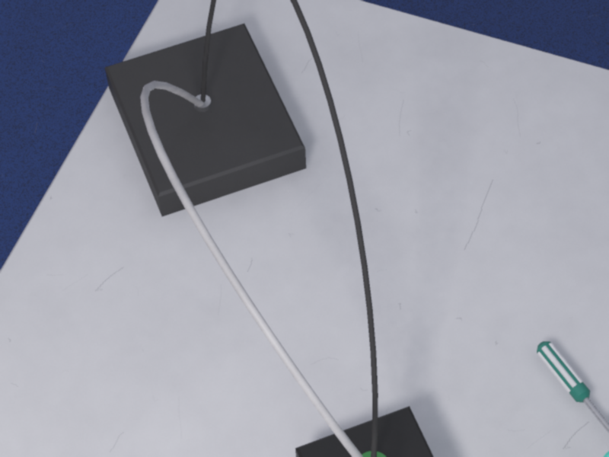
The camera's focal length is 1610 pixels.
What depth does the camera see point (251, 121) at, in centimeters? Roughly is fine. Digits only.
118
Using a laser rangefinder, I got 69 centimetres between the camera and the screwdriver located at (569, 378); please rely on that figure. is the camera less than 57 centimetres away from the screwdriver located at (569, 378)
nope
